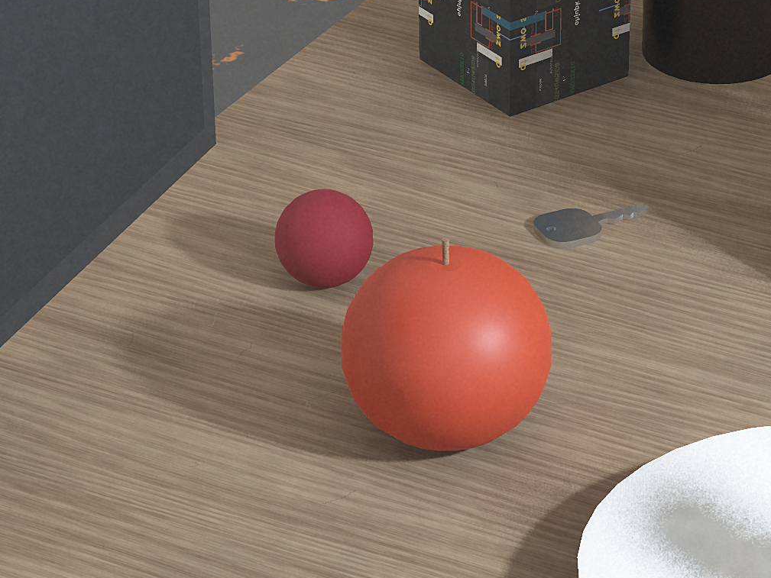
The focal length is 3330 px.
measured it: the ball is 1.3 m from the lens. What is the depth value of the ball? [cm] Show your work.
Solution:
Depth ~ 130.0 cm (from the question)
There's nothing to calculate: the depth is 130.0 cm.
